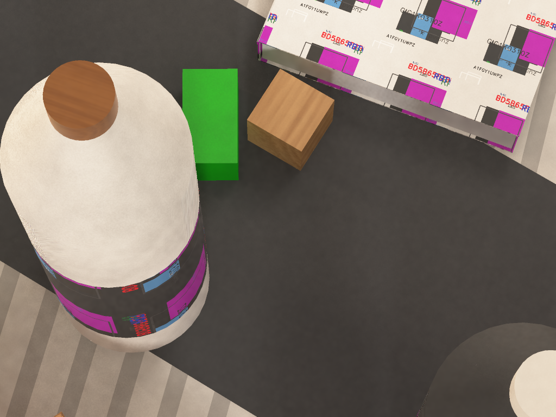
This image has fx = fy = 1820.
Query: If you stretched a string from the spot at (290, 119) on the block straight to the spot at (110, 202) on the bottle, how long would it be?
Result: 26 centimetres
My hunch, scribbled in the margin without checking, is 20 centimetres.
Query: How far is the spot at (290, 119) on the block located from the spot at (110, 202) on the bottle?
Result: 26 centimetres
